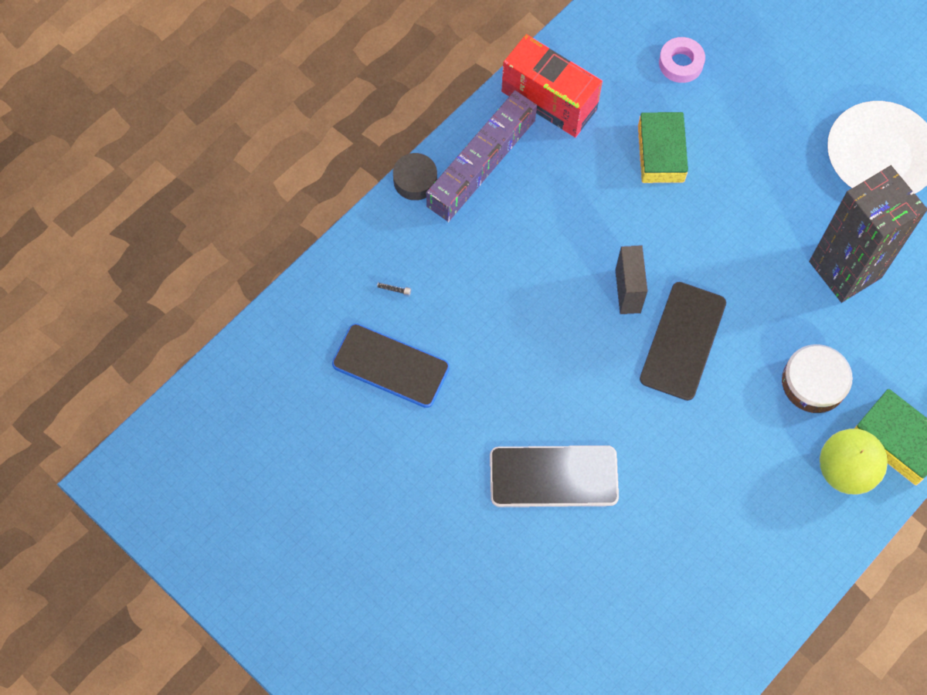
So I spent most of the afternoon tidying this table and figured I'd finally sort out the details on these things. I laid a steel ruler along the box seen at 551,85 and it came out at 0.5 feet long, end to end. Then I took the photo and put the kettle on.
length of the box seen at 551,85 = 0.5 feet
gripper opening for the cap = 0.2 feet
